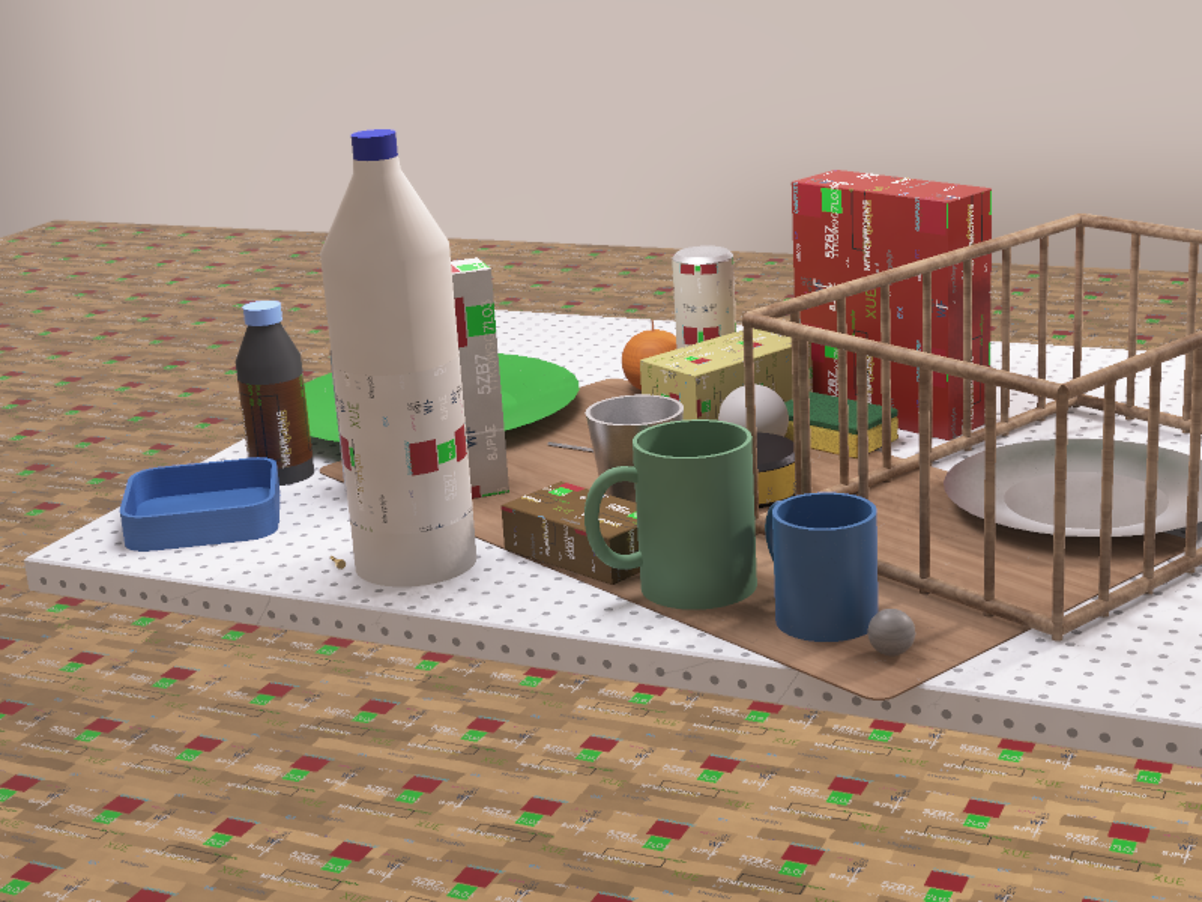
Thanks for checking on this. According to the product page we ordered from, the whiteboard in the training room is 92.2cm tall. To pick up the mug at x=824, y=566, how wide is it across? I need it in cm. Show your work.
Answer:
Distance from the camera ~ 119.6 cm
Endpoints: (775, 568), (877, 566)
Span in pixels = sqrt((877 - 775)**2 + (568 - 566)**2) = 102 px
Focal length ~ 1890 px
Physical span = distance from the camera * span in pixels / focal length = 119.6 * 102 / 1890 = 6.5 cm
